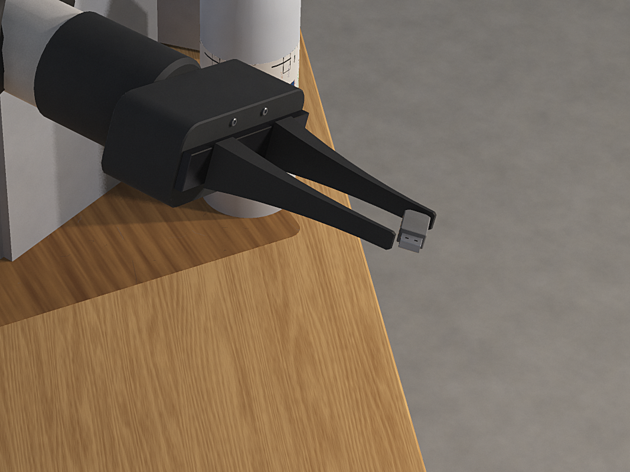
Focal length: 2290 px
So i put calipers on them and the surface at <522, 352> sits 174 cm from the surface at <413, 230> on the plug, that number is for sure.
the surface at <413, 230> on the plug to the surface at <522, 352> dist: 174 cm
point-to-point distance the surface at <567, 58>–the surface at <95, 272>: 186 cm
